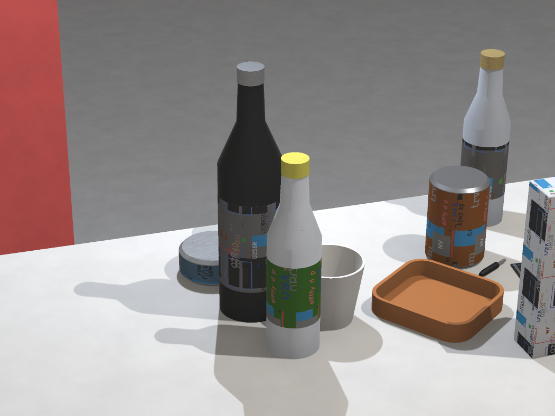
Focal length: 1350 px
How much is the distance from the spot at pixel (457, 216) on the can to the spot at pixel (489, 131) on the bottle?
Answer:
Approximately 0.14 metres
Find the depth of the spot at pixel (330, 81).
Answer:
Approximately 4.26 metres
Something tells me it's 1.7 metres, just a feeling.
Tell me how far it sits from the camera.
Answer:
Approximately 4.26 metres
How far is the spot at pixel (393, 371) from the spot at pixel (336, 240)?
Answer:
Approximately 0.3 metres
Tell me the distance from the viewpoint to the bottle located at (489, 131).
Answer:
Approximately 1.71 metres
